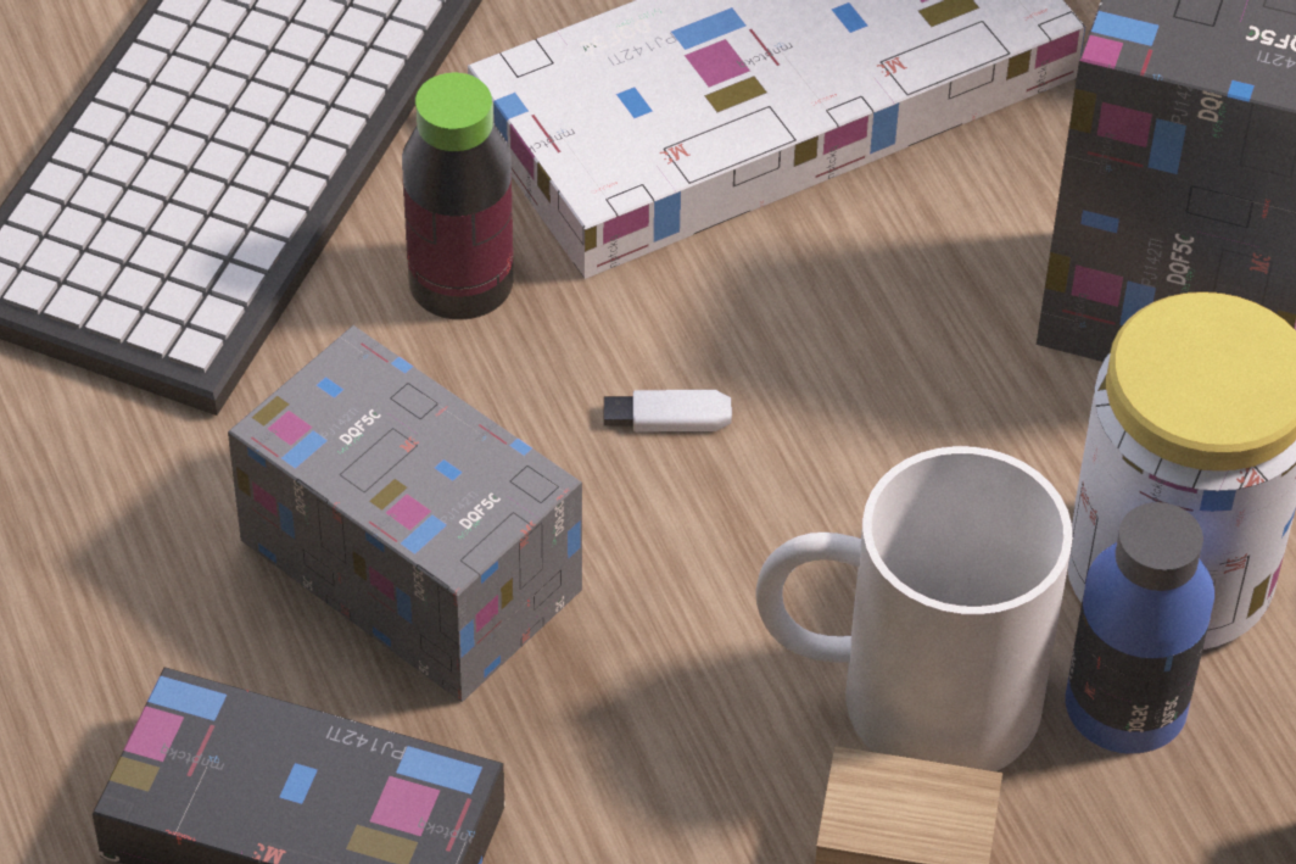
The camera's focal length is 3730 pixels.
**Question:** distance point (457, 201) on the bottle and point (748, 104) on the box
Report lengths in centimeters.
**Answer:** 16

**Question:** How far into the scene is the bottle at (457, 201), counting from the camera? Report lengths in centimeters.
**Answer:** 148

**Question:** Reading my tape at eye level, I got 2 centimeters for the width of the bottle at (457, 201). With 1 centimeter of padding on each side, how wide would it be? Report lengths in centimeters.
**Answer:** 4

